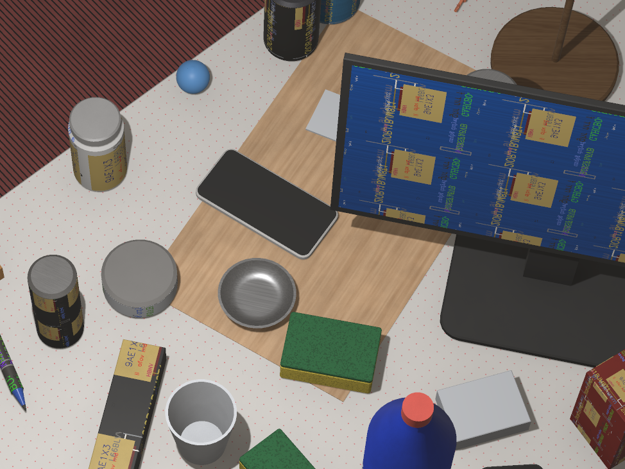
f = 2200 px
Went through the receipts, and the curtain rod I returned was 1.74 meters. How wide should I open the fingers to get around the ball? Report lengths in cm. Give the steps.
Depth ≈ 256.9 cm
Edges: (181, 65), (204, 88)
Size in pixels = √((204 − 181)² + (88 − 65)²) = 33 px
Real size = depth × size in pixels ÷ focal length = 256.9 × 33 ÷ 2200 = 3.9 cm
